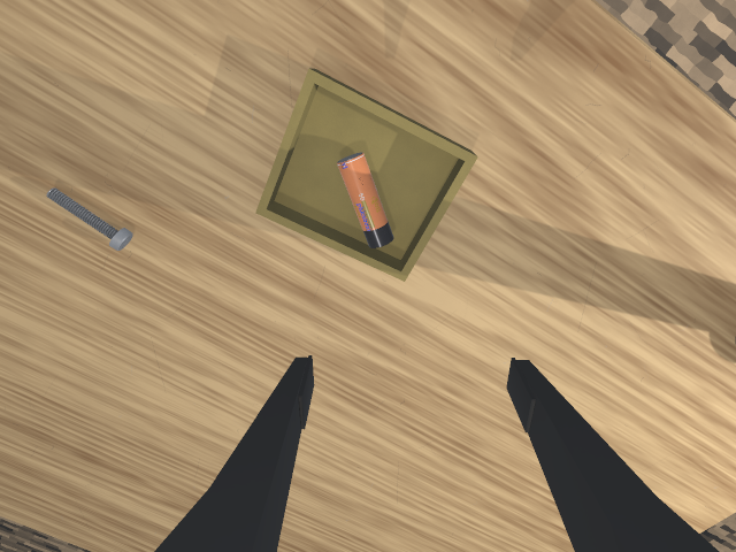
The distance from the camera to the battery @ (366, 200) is 12 inches.
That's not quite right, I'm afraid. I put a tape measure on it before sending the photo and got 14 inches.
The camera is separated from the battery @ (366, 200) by 14 inches.
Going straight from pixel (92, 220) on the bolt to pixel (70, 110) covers 4 inches.
